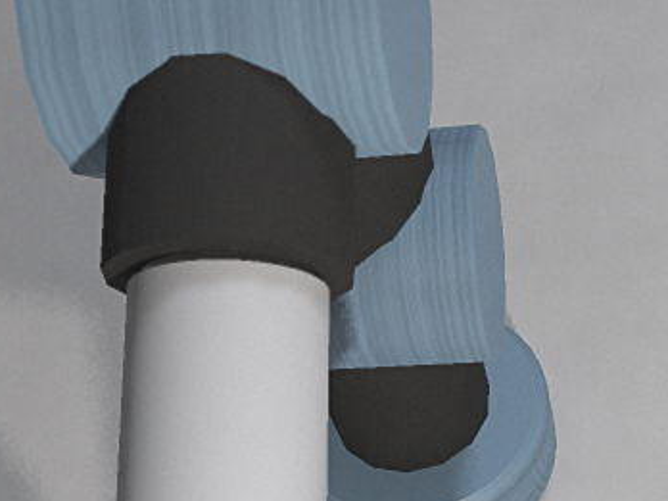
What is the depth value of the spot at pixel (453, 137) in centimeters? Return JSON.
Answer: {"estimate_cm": 50.9}
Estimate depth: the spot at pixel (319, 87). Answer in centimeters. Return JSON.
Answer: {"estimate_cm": 36.3}
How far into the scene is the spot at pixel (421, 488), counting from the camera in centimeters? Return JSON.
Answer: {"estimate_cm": 57.6}
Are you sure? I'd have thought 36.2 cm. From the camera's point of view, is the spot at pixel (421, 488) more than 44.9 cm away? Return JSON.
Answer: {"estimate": true}
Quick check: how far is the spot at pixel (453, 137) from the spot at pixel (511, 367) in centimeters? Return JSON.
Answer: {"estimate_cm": 12.6}
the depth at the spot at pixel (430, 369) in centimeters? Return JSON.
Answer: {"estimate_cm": 54.2}
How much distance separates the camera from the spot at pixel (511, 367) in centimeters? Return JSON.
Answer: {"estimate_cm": 60.2}
